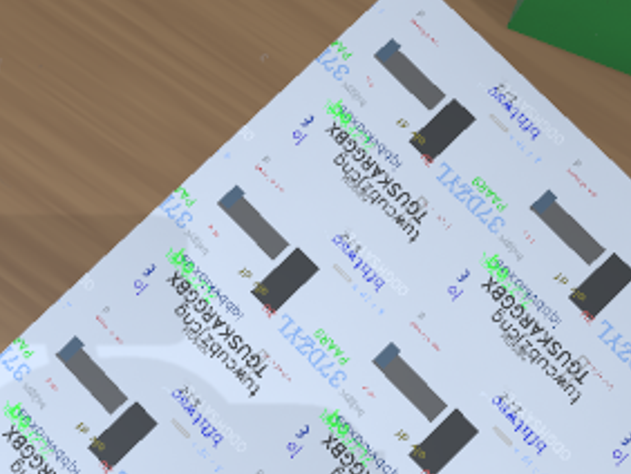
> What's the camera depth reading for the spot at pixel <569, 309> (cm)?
24.5 centimeters.
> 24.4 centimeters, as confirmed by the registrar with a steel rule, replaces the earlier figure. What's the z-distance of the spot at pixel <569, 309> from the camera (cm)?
24.4 centimeters.
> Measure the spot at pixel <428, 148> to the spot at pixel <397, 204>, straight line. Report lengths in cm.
2.2 centimeters.
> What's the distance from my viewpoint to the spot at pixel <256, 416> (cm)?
23.2 centimeters.
